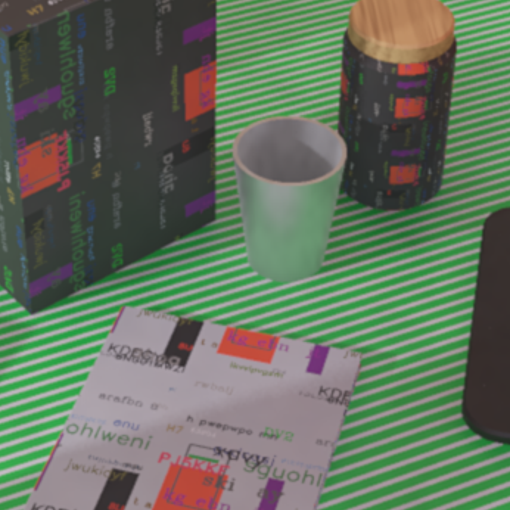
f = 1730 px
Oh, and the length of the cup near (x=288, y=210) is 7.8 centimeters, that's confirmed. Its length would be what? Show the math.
Real size = 7.8 cm (given)
No estimate is needed, so the answer is 7.8 cm.
